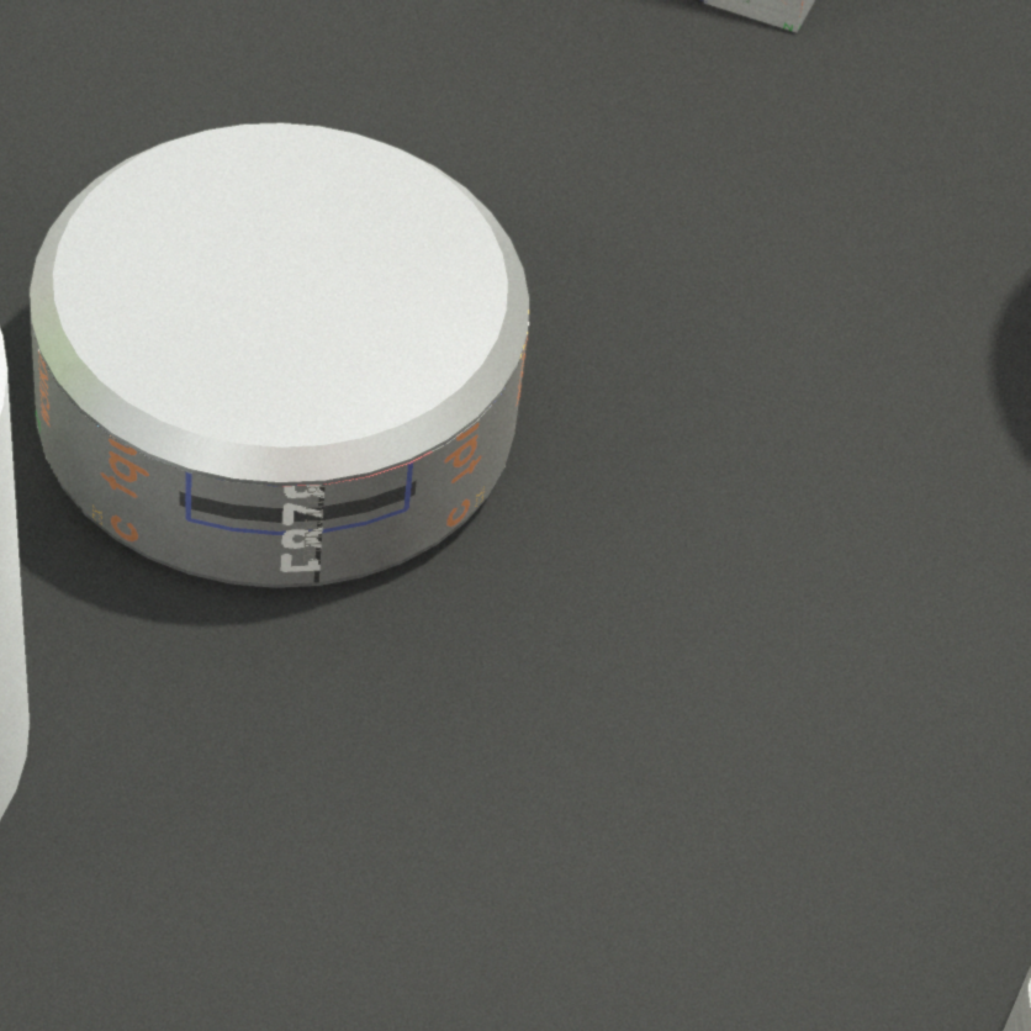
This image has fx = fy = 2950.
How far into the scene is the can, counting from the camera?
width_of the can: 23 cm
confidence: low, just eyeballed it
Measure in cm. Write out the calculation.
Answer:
Actual size ≈ 8.2 cm
Opposite edges: (34, 367), (525, 343)
Size in pixels = √((525 - 34)² + (367 - 343)²) = 492 px
Depth = focal length · actual size / size in pixels = 2950 · 8.2 / 492 = 49.2 cm
